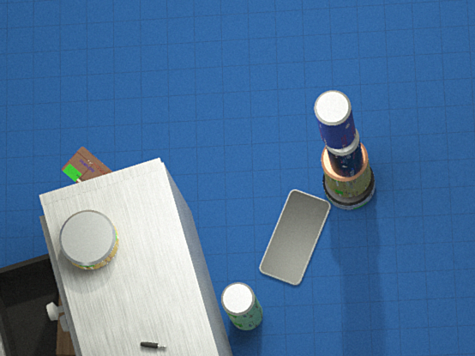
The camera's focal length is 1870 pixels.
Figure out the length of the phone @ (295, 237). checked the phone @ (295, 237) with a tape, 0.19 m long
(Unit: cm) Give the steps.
Actual size = 19.0 cm, as given
Answer: 19.0 cm
